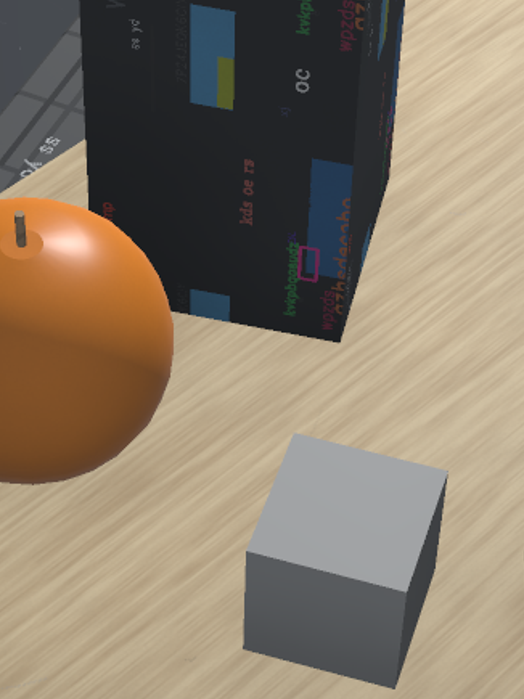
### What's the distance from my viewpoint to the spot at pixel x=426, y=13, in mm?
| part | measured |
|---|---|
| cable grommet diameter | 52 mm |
about 749 millimeters

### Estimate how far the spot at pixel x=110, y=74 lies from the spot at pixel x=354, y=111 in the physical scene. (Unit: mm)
about 64 millimeters

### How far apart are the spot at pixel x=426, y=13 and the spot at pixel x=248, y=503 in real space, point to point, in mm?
about 214 millimeters

